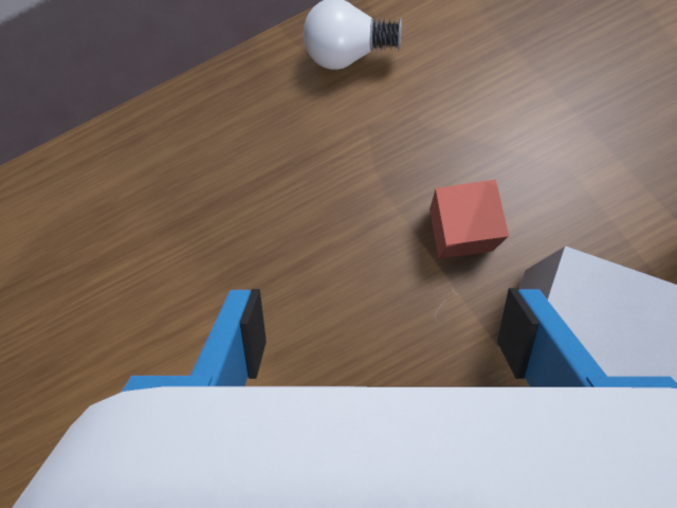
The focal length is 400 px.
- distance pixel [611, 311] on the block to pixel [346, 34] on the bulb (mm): 185
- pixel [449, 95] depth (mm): 236
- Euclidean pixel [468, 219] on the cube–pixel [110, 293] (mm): 199
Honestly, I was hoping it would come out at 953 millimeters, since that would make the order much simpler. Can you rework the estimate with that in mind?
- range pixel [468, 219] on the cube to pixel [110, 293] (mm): 199
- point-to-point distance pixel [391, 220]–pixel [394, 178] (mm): 25
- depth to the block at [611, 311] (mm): 153
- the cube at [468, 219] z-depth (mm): 188
